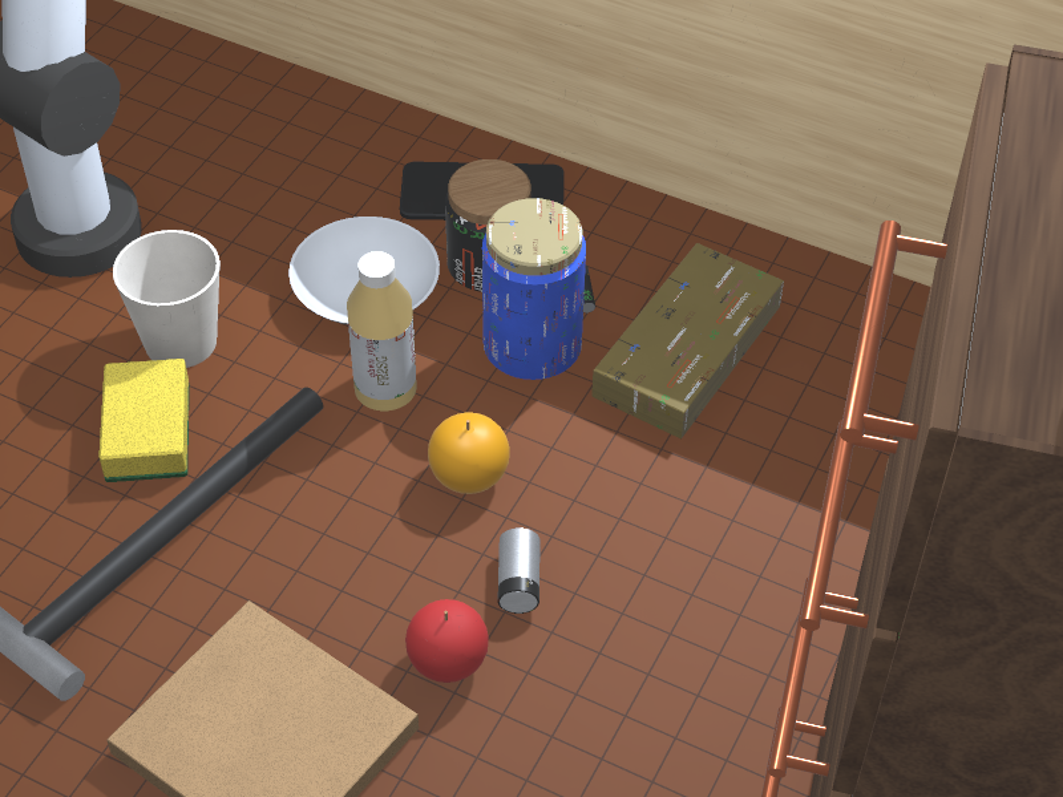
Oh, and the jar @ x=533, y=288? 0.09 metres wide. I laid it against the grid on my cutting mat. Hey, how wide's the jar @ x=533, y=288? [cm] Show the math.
Physical size ≈ 9.0 cm (as stated)
So the width is 9.0 cm.
